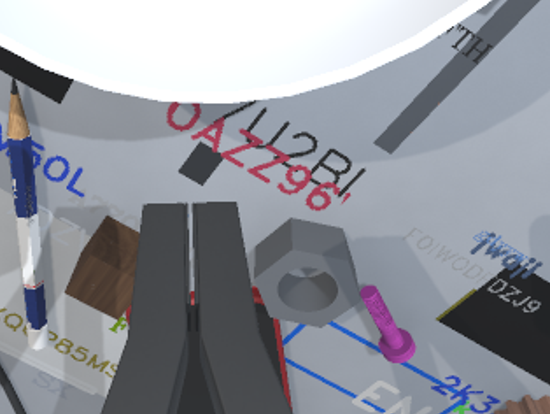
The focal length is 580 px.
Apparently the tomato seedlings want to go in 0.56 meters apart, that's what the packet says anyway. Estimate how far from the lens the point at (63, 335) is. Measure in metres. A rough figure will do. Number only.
0.3
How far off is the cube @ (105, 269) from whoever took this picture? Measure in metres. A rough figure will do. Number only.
0.23
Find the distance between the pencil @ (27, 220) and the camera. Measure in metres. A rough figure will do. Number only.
0.24
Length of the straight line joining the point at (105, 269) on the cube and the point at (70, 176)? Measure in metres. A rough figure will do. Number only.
0.04
